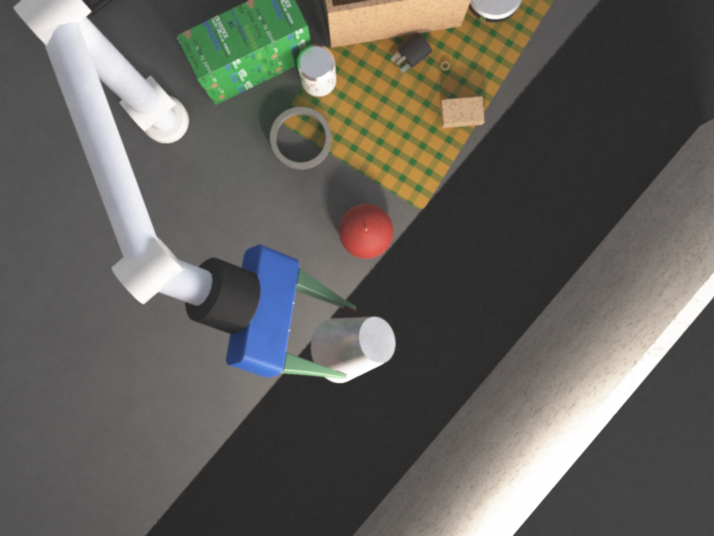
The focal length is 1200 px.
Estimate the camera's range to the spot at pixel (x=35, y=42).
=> 1.83 m
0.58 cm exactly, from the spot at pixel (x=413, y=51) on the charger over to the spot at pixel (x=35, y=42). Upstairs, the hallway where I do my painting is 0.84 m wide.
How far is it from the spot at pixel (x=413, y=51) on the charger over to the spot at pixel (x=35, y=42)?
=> Roughly 0.58 m. The 0.58 cm figure must have the wrong number or unit.
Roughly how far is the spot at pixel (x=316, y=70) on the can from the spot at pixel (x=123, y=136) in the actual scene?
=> 0.34 m
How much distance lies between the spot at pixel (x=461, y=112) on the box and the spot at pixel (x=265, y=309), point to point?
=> 0.57 m
